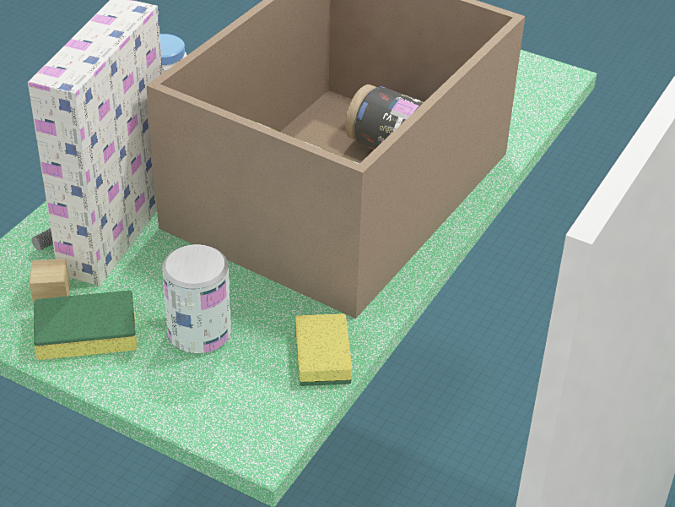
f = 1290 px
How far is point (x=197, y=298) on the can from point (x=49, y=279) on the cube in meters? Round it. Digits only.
0.2
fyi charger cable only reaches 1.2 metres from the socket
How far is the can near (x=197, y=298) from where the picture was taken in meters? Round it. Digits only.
1.4
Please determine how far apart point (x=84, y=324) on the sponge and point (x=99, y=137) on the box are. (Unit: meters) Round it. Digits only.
0.2
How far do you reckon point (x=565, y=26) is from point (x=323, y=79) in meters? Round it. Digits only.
2.1
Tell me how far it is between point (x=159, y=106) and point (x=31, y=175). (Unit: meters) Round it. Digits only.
1.8
